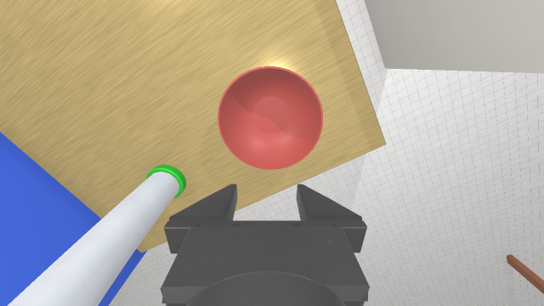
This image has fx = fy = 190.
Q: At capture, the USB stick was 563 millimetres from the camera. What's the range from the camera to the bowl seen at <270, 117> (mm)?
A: 411 millimetres.
